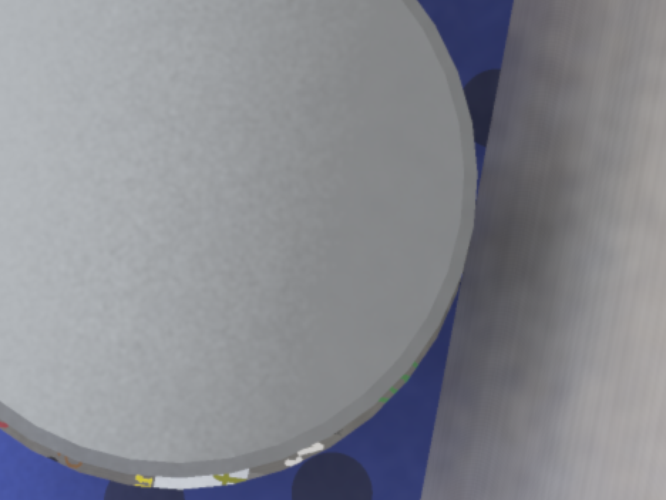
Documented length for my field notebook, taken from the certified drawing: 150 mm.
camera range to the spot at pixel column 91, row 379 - 172 mm
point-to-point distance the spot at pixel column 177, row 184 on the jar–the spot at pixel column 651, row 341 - 57 mm
